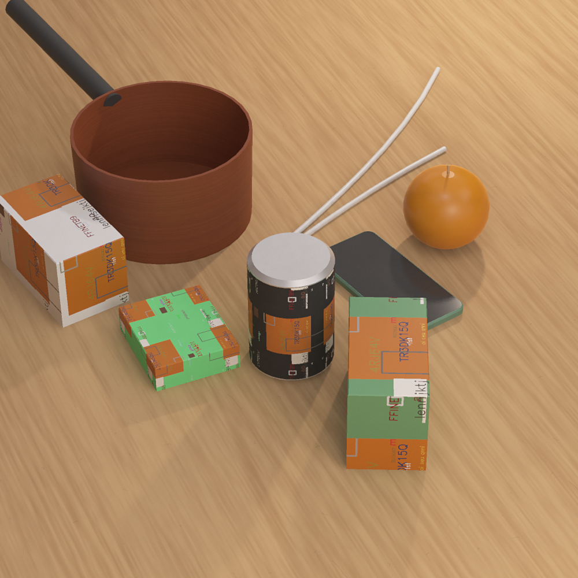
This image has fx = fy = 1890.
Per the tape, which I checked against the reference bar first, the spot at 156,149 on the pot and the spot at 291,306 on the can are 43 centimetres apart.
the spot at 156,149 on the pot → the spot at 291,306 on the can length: 43 centimetres.
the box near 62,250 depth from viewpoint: 196 centimetres.
